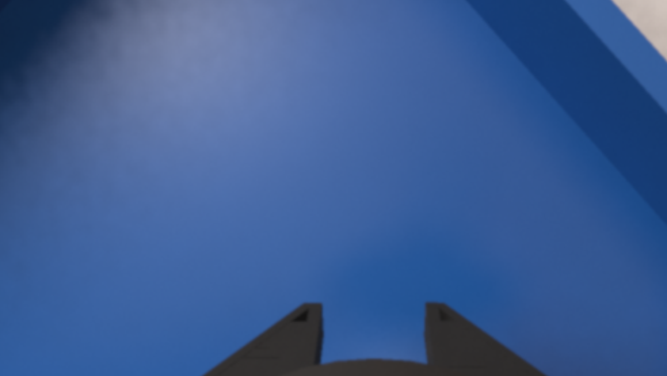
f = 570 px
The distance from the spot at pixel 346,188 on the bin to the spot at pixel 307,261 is 2.9 centimeters.
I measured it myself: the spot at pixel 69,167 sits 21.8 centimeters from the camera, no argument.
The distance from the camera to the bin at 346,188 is 19.9 centimeters.
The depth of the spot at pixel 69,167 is 21.8 centimeters.
